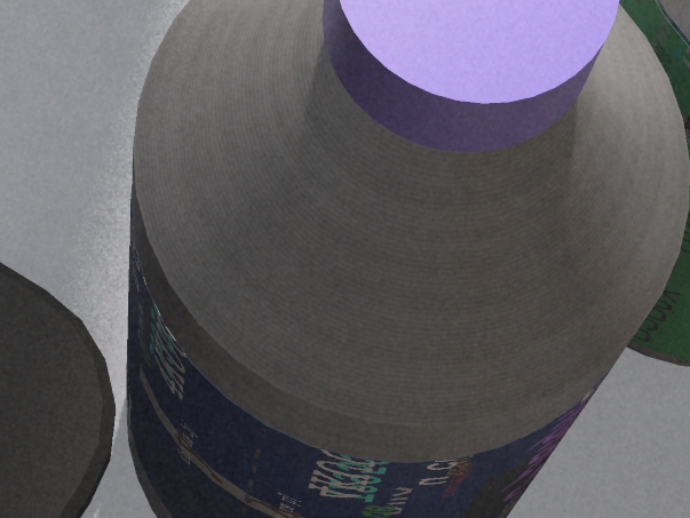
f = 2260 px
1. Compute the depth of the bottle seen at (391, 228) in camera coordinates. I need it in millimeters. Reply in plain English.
The camera sees the bottle seen at (391, 228) at a depth of 252 millimeters.
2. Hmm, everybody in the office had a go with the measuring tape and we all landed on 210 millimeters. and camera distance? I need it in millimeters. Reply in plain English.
Along the camera's viewing axis, the bottle seen at (391, 228) is 210 millimeters out.
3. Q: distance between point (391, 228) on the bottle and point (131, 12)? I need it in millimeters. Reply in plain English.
Between point (391, 228) on the bottle and point (131, 12), the distance is 142 millimeters.
